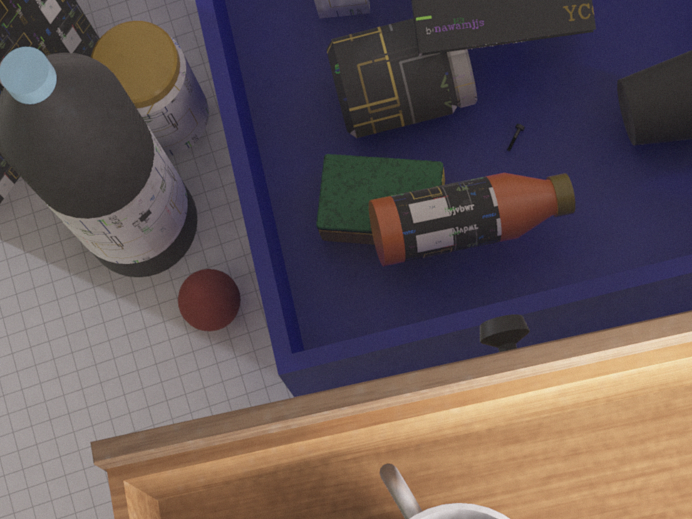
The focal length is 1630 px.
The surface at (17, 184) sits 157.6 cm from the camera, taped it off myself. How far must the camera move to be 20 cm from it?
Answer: 137.6 cm
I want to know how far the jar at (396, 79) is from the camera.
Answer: Approximately 146.5 cm
